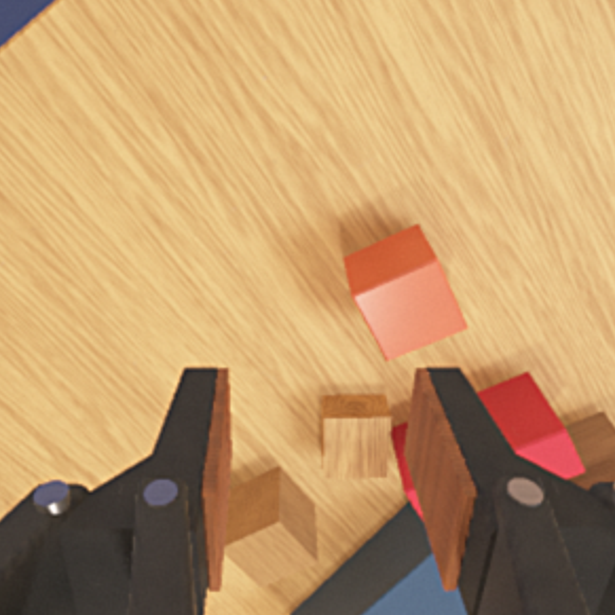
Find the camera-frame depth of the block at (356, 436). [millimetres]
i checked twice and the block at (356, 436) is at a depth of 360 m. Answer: About 355 mm, going by the photo. Is 360 m a typo?
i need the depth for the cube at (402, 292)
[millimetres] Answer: 277 mm
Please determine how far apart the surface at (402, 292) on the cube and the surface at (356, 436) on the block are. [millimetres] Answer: 116 mm
